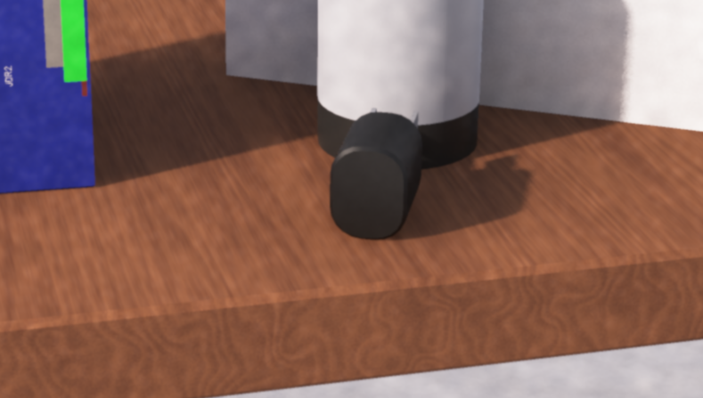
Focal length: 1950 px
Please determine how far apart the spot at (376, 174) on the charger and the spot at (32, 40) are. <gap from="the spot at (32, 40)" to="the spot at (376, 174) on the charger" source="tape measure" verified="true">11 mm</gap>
Roughly 10.9 cm. The 11 mm figure must have the wrong number or unit.

